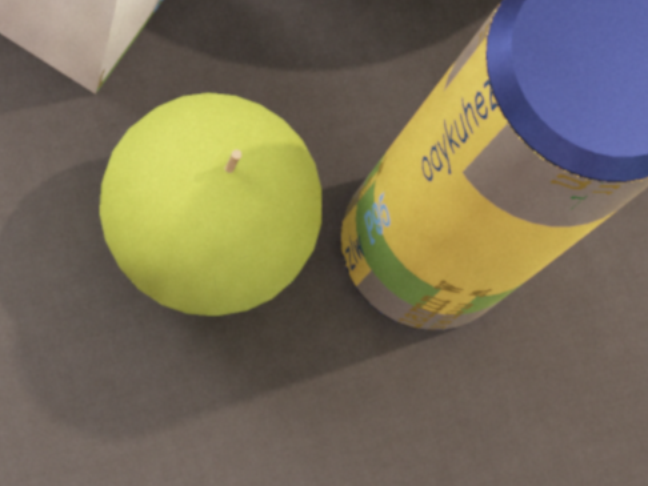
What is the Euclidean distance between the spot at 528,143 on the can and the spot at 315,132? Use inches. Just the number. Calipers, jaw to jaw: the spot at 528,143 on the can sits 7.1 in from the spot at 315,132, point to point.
7.1
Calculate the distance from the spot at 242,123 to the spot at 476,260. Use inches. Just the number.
3.6
